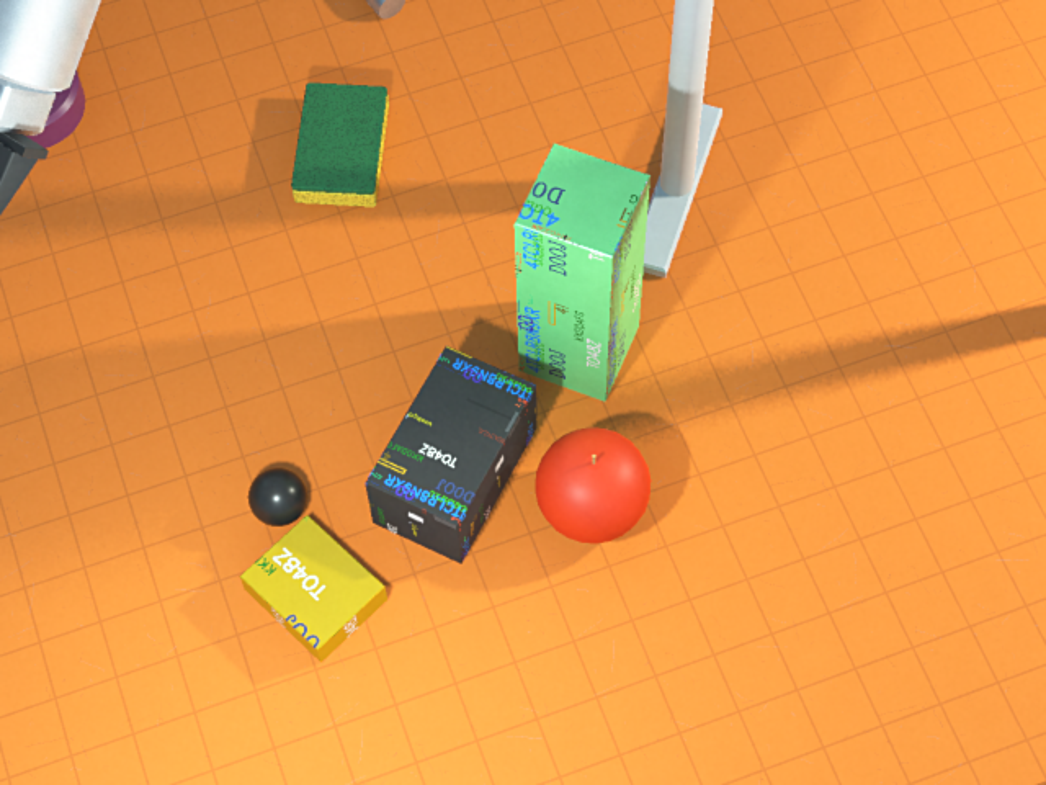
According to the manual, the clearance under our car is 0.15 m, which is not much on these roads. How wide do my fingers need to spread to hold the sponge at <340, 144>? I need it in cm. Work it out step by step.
Depth ~ 161.0 cm
Opposite edges: (298, 139), (382, 149)
Span in the image = sqrt((382 - 298)**2 + (149 - 139)**2) = 85 px
Focal length ~ 2040 px
Actual span = depth * span in the image / focal length = 161.0 * 85 / 2040 = 6.7 cm
